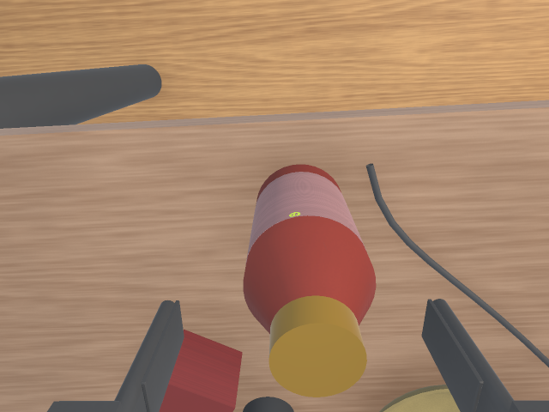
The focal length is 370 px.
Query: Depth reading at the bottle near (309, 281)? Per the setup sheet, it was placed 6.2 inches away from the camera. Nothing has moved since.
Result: 6.2 inches.
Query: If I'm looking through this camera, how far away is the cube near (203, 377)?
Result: Around 12 inches.
